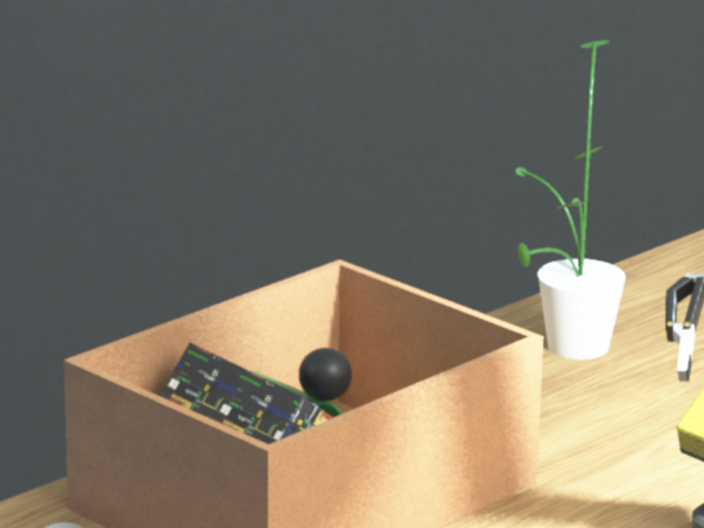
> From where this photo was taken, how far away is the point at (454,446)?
301 cm.
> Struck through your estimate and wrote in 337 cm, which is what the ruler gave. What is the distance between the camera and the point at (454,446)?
337 cm.
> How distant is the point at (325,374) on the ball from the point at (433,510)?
20 cm.
